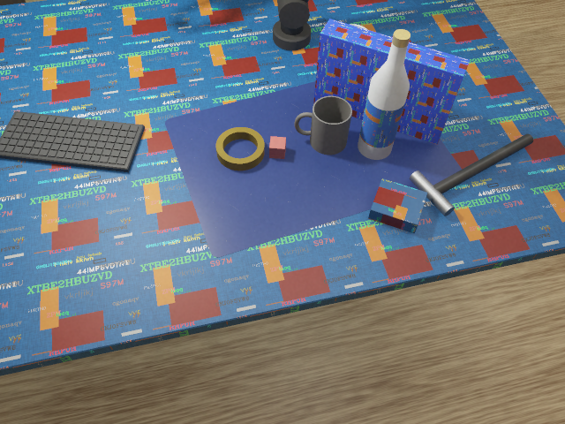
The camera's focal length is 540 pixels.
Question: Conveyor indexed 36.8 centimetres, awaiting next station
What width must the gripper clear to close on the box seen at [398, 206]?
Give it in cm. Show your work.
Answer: Depth ≈ 107.2 cm
Edge pixels: (374, 198), (421, 213)
Apparent span = √((421 - 374)² + (213 - 198)²) = 49 px
Physical span = depth · apparent span / focal length = 107.2 · 49 / 540 = 9.7 cm
